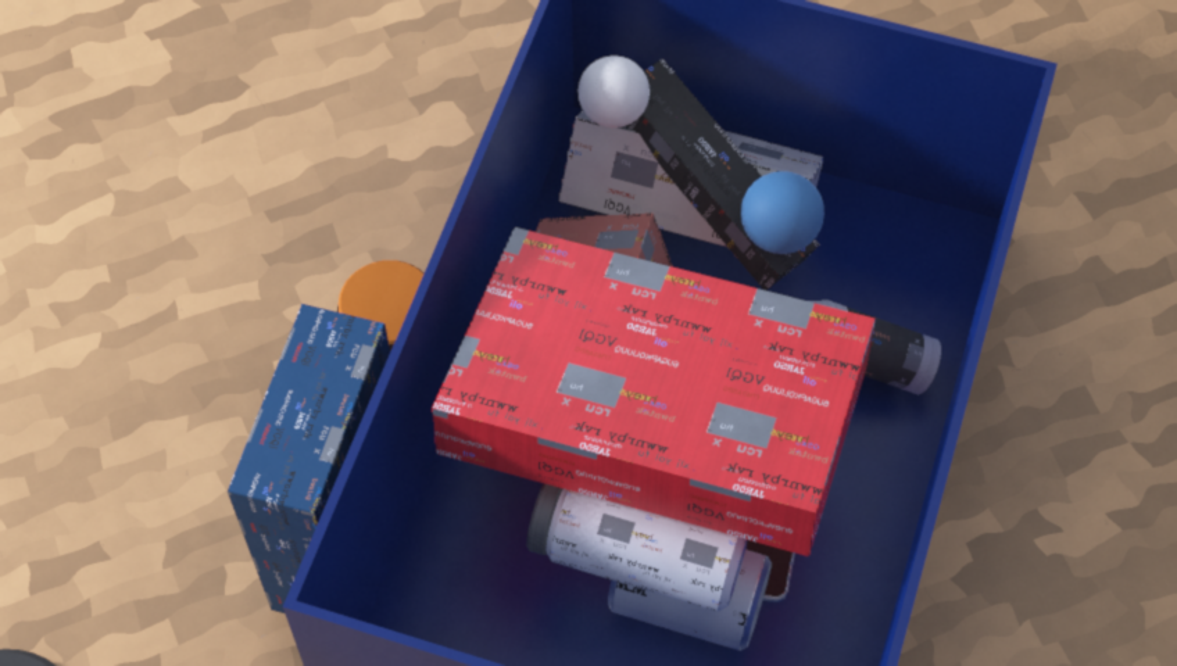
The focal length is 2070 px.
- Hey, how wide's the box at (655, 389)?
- 0.19 m.
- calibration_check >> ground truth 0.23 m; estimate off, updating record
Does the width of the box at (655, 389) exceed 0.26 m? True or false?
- False.
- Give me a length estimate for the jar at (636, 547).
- 0.19 m.
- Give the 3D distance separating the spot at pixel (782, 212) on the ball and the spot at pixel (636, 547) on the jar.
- 0.37 m.
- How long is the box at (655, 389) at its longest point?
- 0.35 m.
